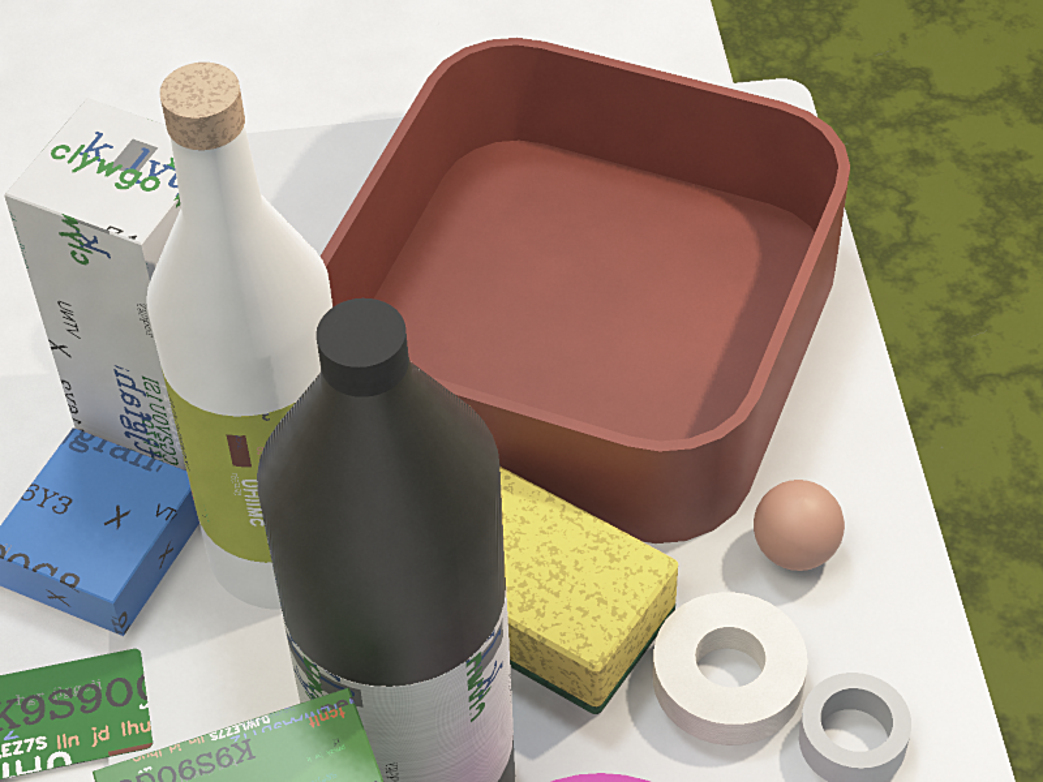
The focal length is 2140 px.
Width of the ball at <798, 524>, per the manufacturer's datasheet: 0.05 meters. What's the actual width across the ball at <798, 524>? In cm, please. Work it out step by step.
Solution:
Physical span ≈ 5.0 cm (your figure)
So the width is 5.0 cm.
